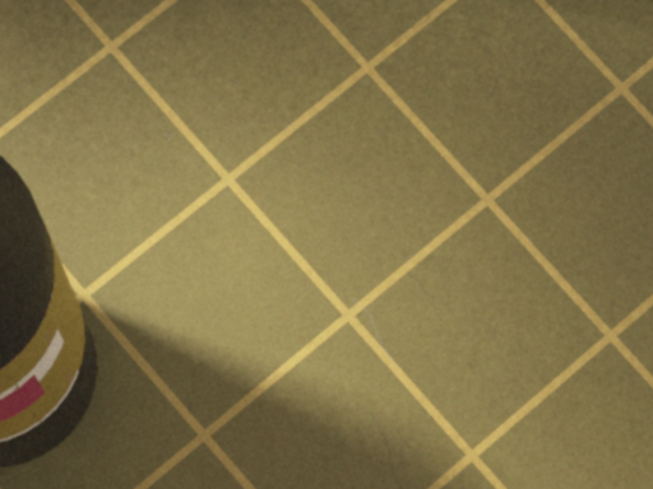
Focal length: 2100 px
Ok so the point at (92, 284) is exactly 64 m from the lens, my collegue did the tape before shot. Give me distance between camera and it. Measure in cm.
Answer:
About 63.8 cm, going by the photo. Is 64 m a typo?
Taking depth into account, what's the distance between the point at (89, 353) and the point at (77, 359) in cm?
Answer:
Around 2.6 cm, point to point.
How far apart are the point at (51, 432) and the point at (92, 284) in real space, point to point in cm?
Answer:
Roughly 5.4 cm.
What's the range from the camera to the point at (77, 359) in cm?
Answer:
Around 58.2 cm.
